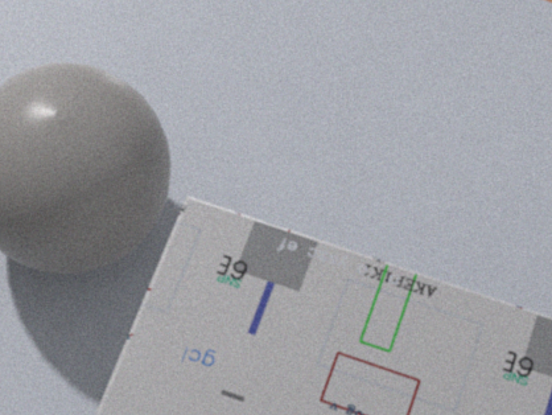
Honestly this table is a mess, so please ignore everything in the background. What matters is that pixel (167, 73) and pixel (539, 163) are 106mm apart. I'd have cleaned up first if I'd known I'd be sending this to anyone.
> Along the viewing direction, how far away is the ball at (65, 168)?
426mm
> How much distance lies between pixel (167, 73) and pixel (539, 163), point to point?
106mm
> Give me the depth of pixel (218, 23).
508mm
